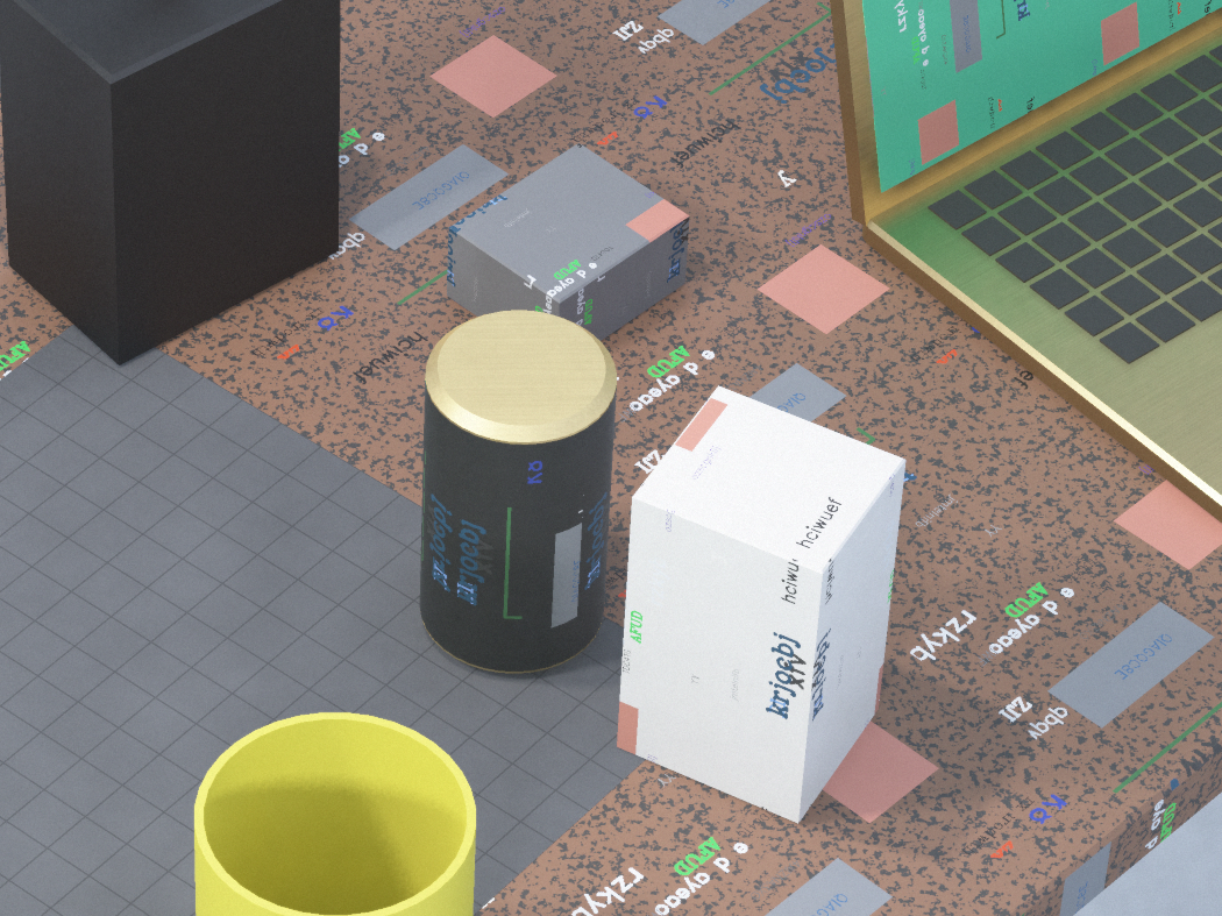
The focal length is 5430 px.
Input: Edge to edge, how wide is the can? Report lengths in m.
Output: Around 0.07 m
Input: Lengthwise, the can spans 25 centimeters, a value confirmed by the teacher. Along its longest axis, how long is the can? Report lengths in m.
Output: 0.25 m
